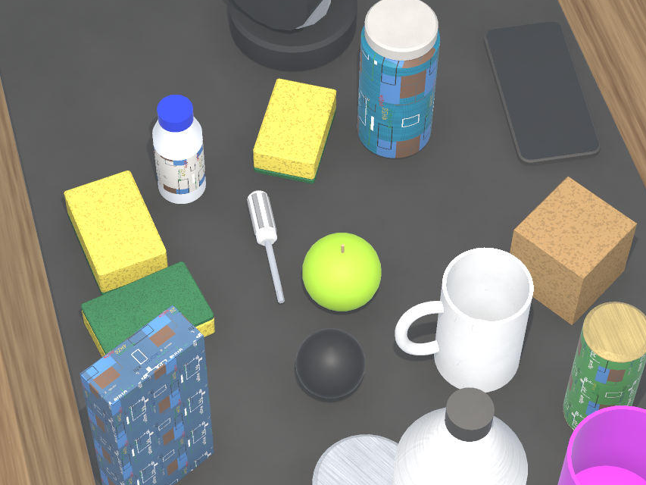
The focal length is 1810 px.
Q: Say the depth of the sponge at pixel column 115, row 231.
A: ~1.53 m
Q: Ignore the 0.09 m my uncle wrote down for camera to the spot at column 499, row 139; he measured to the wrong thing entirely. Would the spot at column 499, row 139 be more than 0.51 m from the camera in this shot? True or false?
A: True
